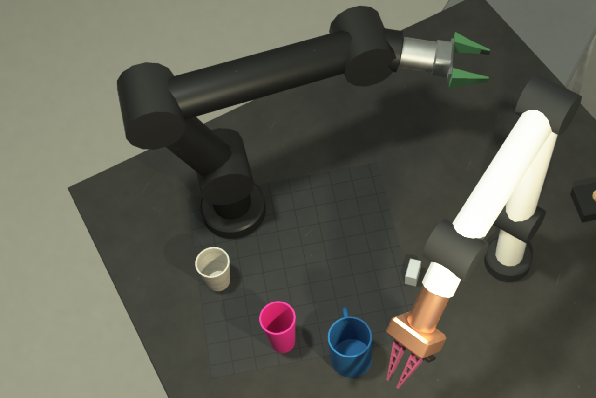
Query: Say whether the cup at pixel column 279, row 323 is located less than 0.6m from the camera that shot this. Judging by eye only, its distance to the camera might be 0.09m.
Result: No
